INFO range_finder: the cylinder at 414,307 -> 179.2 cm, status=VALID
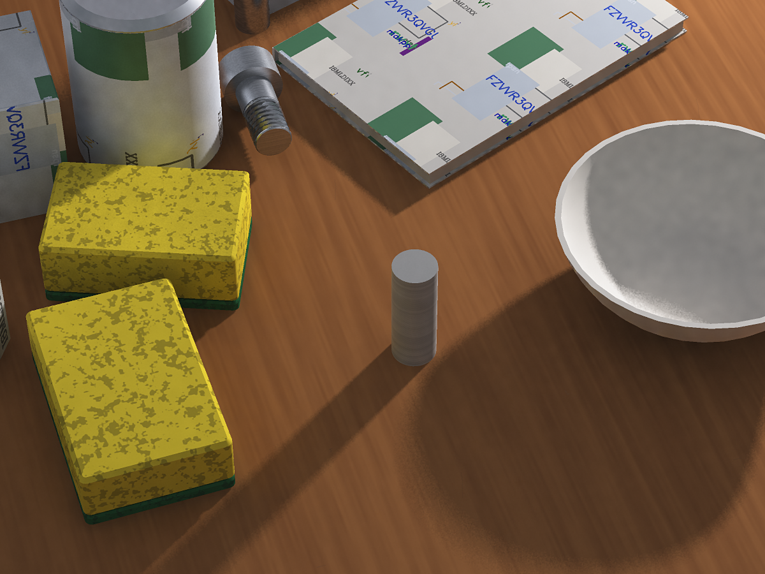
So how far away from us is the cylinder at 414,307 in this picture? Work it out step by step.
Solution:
Depth ≈ 179.2 cm, as given
No estimate is needed, so the answer is 179.2 cm.
